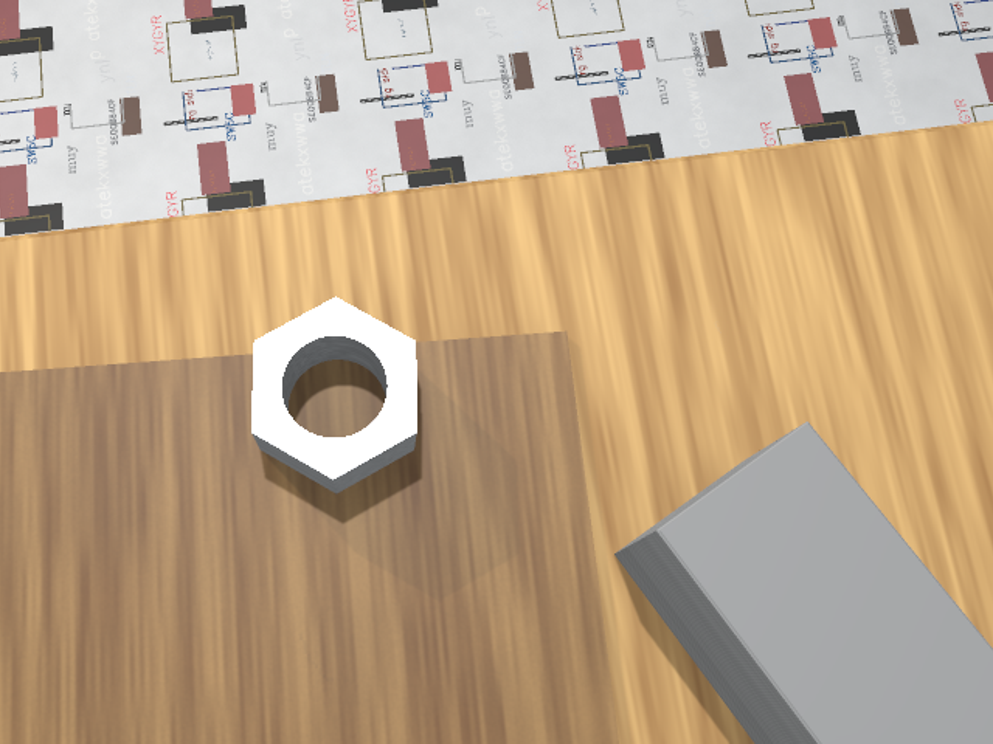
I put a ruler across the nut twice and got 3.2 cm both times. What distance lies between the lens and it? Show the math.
True span ≈ 3.2 cm, as given
Edge pixels: (253, 395), (415, 395)
Apparent span = 415 − 253 = 162 px
Focal length ≈ 1130 px
Distance from the camera = focal length × true span / apparent span = 1130 × 3.2 / 162 = 22.3 cm
